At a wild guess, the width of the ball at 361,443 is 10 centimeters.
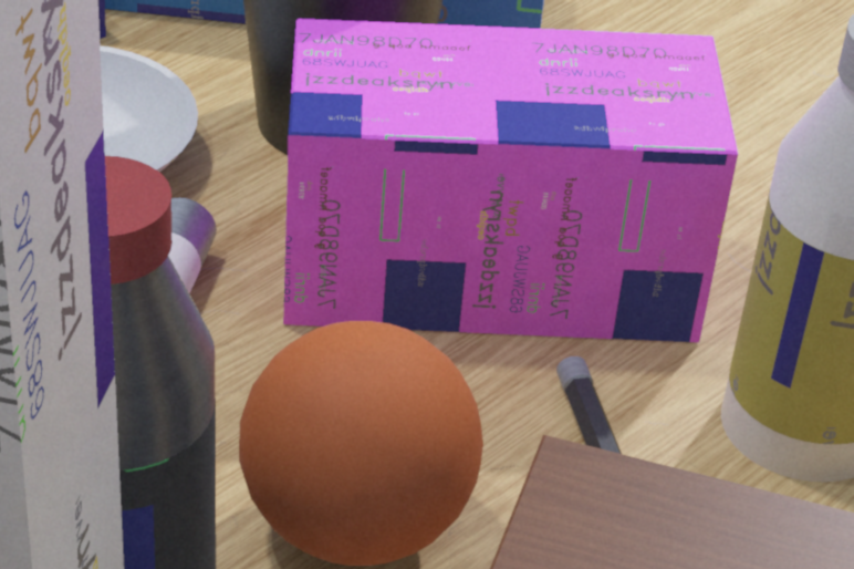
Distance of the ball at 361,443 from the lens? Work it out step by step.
Actual span ≈ 6.5 cm
Endpoints: (239, 443), (482, 443)
Span in pixels = 482 - 239 = 243 px
Focal length ≈ 2040 px
Distance from the camera = focal length · actual span / span in pixels = 2040 · 6.5 / 243 = 54.6 cm
